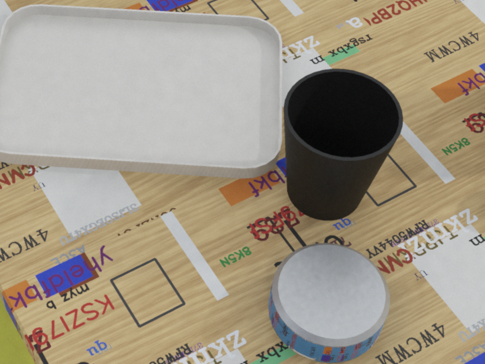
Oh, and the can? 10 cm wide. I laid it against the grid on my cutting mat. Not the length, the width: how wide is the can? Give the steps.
Real size ≈ 10.0 cm, as given
So the width is 10.0 cm.
